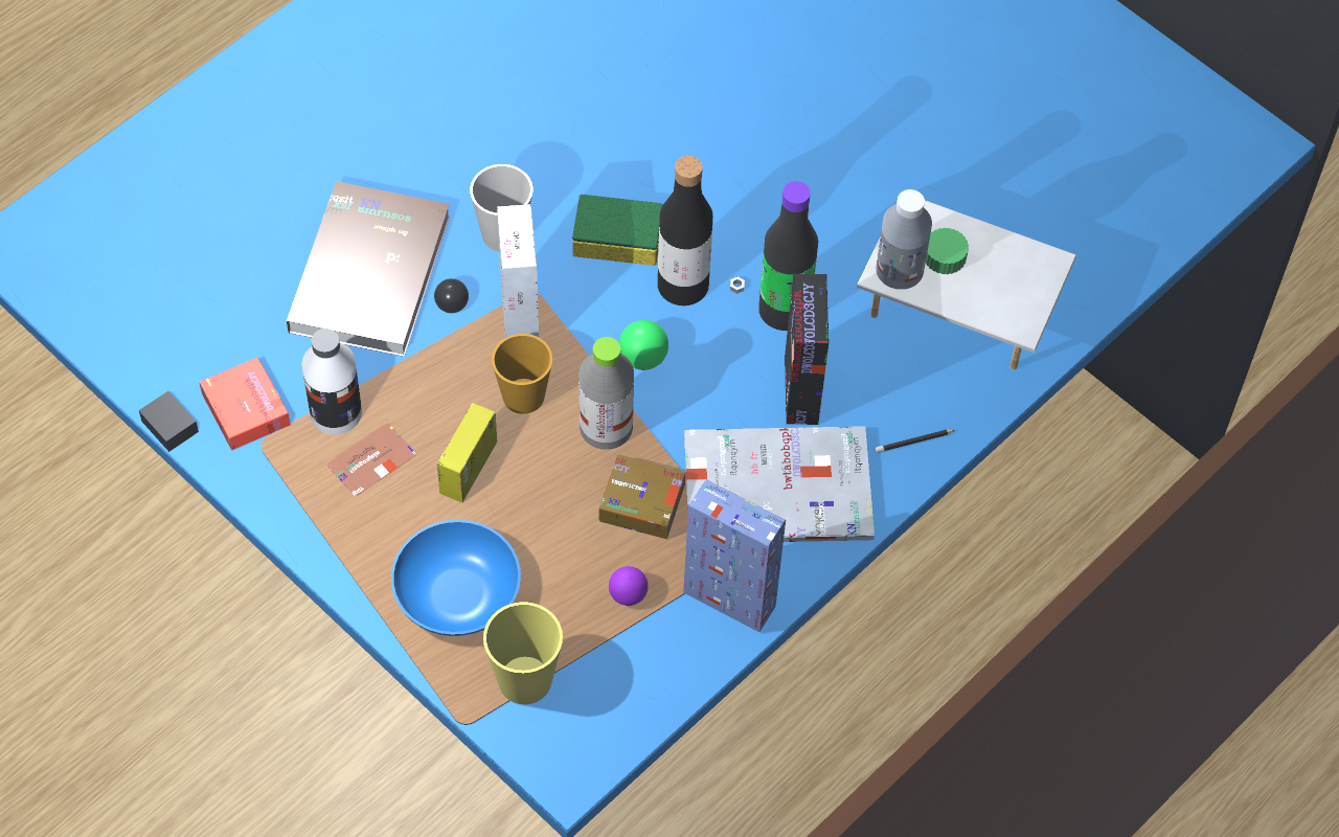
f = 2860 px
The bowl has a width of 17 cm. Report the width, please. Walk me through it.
Actual size ≈ 17.0 cm, as given
There's nothing to calculate: the width is 17.0 cm.
